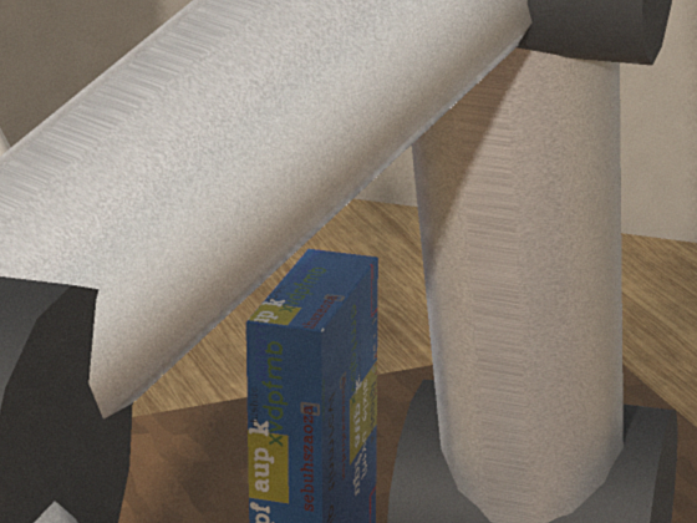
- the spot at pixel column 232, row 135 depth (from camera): 24.2 inches
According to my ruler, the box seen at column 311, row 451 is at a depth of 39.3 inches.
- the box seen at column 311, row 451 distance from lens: 39.3 inches
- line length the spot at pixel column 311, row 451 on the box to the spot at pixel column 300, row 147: 15.4 inches
